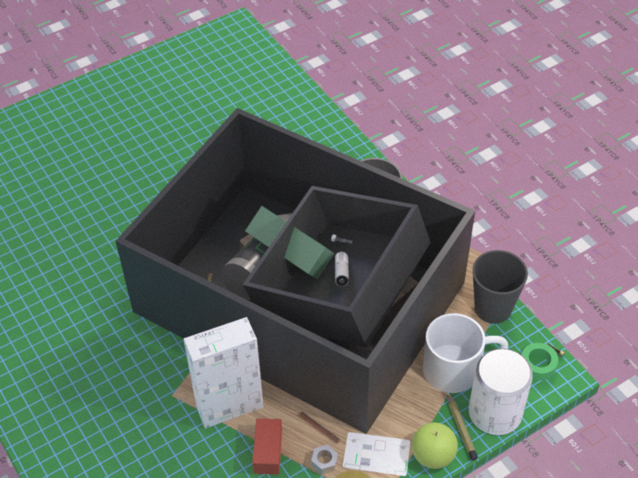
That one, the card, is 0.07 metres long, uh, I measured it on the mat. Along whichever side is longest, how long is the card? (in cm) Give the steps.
True span = 7.0 cm (given)
No estimate is needed, so the answer is 7.0 cm.
